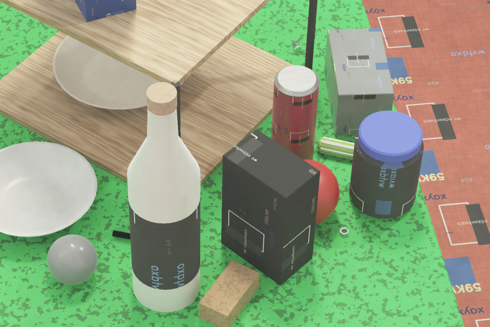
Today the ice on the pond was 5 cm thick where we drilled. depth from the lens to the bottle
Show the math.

Physical span ≈ 7.4 cm
Opposite edges: (128, 197), (200, 197)
Apparent span = 200 - 128 = 72 px
Focal length ≈ 1420 px
Distance from the camera = focal length × physical span / apparent span = 1420 × 7.4 / 72 = 145.9 cm
